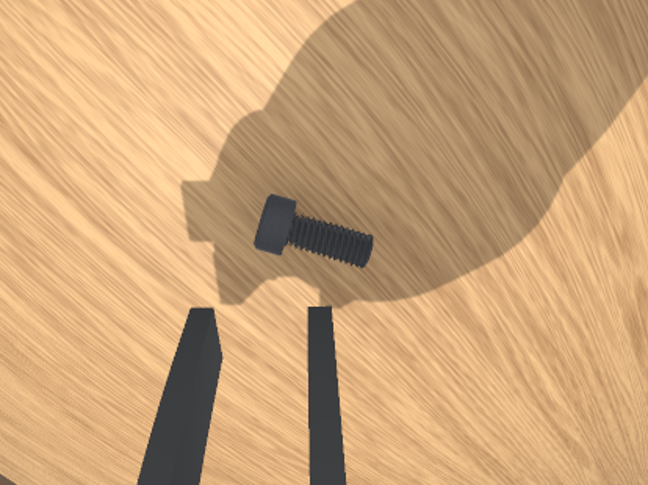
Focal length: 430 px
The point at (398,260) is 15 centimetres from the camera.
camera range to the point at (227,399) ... 19 centimetres
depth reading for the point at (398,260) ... 15 centimetres
